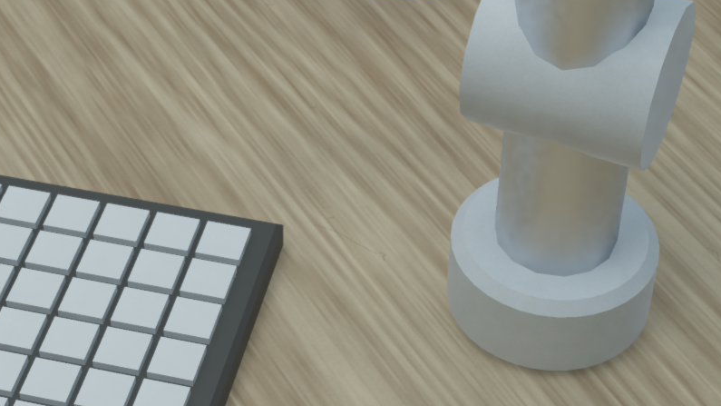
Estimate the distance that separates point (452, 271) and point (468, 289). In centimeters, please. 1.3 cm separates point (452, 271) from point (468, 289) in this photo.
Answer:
Based on your figure, 1.3cm.
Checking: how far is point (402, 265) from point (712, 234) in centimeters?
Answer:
I get 10.8cm.
